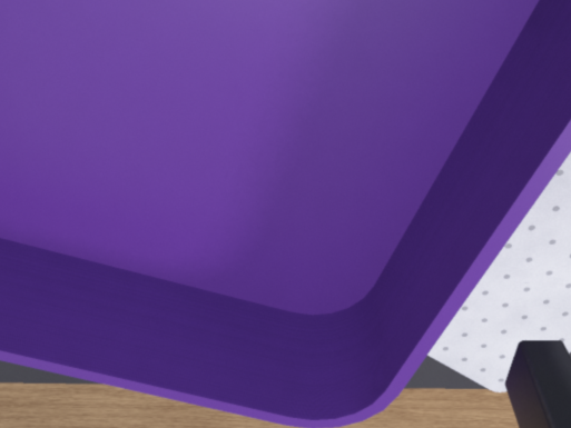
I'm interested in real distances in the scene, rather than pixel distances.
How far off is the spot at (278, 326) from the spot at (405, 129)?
4.6 inches

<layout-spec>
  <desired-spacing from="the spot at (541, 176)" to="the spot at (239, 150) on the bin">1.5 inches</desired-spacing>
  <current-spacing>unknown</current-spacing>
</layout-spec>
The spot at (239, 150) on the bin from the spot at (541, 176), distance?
4.8 inches

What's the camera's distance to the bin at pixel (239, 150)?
11.5 inches

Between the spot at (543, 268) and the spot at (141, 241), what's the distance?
7.4 inches

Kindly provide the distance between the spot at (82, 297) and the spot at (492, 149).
7.4 inches

